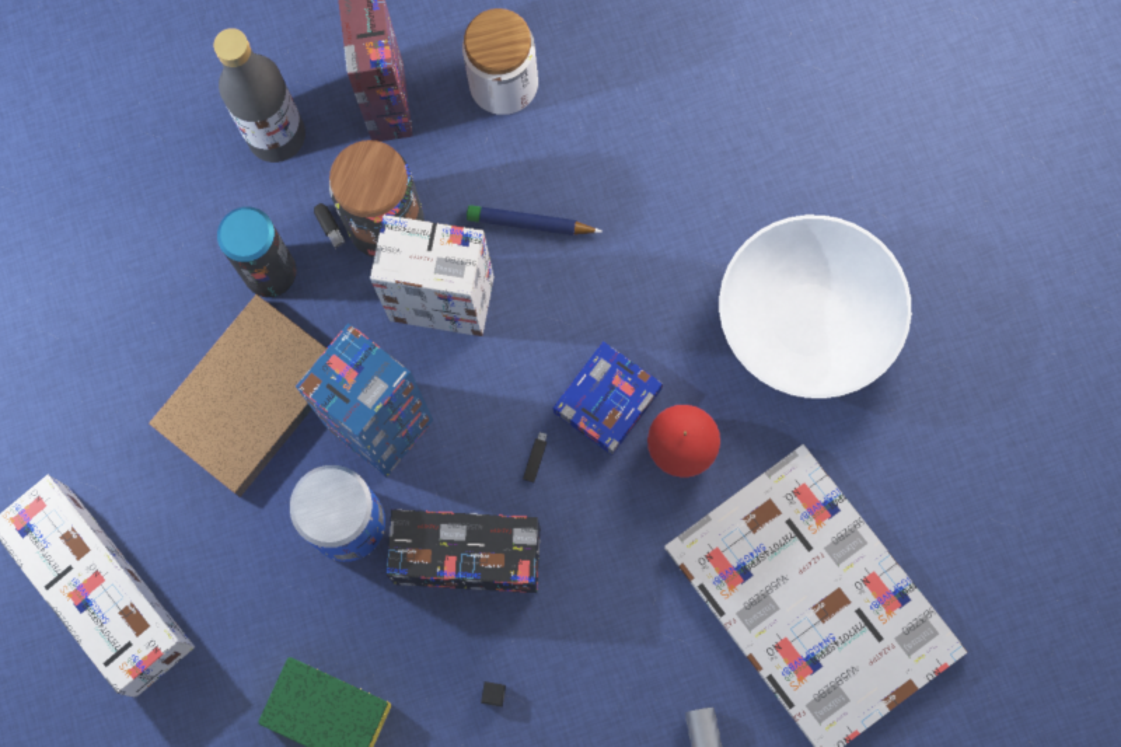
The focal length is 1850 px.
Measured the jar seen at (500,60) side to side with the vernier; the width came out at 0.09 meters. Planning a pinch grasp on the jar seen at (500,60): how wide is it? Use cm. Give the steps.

Real span = 9.0 cm (your figure)
No estimate is needed, so the answer is 9.0 cm.
